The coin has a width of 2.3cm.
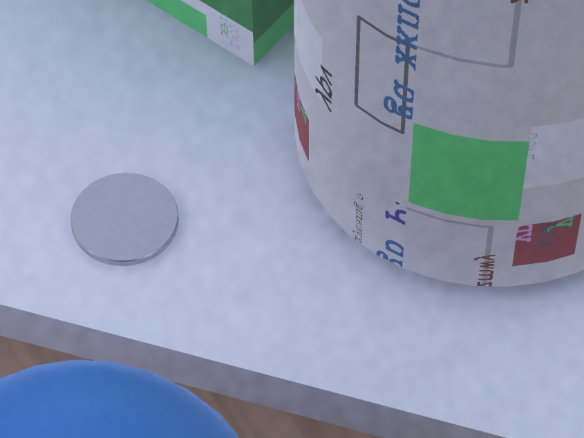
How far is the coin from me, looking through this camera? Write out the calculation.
Physical size ≈ 2.3 cm (as stated)
Edge pixels: (70, 219), (177, 219)
Apparent size = 177 - 70 = 107 px
Focal length ≈ 2310 px
Depth = focal length · physical size / apparent size = 2310 · 2.3 / 107 = 49.7 cm
